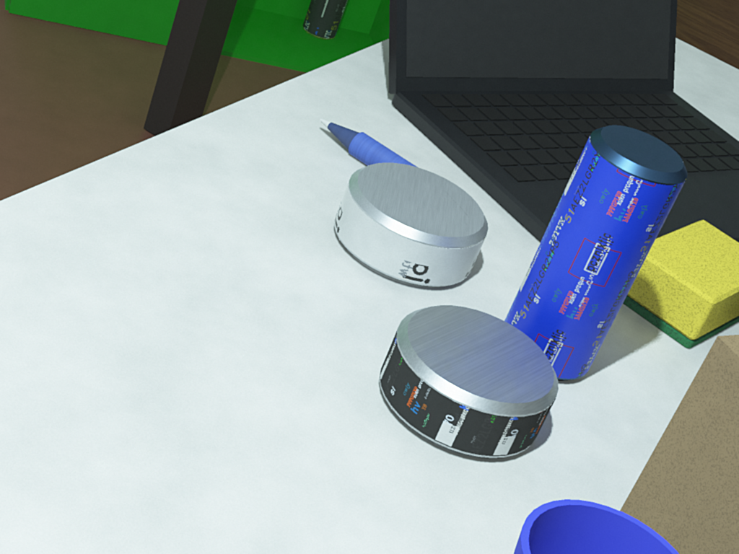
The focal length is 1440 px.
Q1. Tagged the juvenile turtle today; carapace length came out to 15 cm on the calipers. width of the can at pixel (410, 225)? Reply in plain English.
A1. The physical width of the can at pixel (410, 225) comes out to 8 cm.

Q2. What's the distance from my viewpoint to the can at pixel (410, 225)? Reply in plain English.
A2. The distance from the camera to the can at pixel (410, 225) is 80 cm.

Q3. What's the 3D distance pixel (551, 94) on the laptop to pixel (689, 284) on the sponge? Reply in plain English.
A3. Measured point to point, pixel (551, 94) on the laptop and pixel (689, 284) on the sponge are 29 cm apart.

